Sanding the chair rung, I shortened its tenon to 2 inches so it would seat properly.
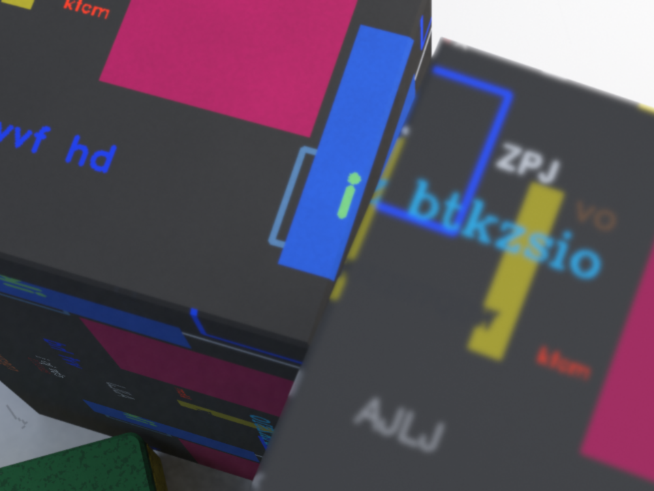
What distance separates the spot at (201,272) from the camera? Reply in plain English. I'd estimate 9 inches.
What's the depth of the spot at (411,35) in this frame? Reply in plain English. The spot at (411,35) sits about 9 inches away.
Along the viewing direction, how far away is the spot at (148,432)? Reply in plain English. Its depth is about 14 inches.
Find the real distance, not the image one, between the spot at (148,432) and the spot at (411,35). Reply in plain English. Roughly 6 inches in a straight line.
